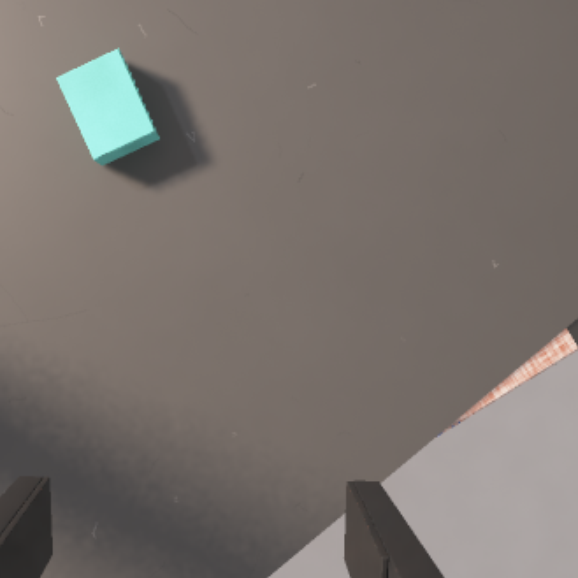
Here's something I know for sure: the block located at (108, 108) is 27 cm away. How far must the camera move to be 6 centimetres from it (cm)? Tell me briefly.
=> That would be 21 centimetres.
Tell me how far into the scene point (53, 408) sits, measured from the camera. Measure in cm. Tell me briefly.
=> 29.7 centimetres from the camera.
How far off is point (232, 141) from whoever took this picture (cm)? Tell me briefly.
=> 29.8 centimetres from the camera.
